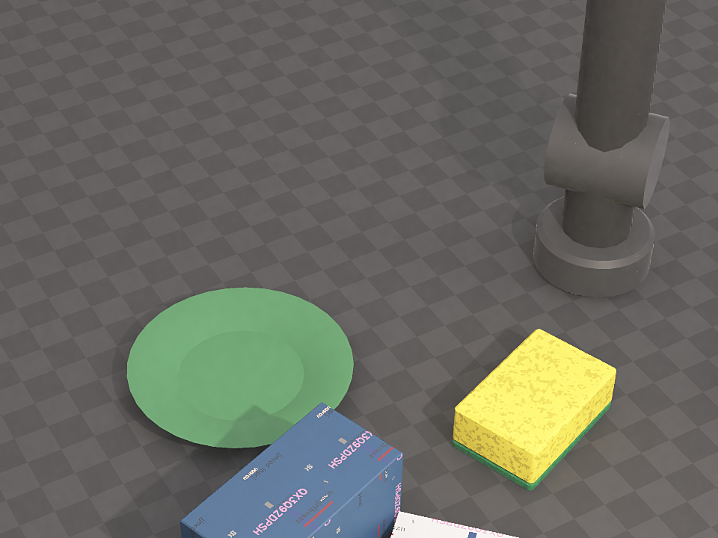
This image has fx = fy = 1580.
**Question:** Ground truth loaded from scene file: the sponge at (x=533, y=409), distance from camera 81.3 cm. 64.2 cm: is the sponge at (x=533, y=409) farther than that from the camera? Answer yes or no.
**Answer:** Yes

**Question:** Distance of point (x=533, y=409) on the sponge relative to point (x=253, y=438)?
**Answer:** 14.5 cm

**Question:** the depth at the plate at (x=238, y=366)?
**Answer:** 87 cm

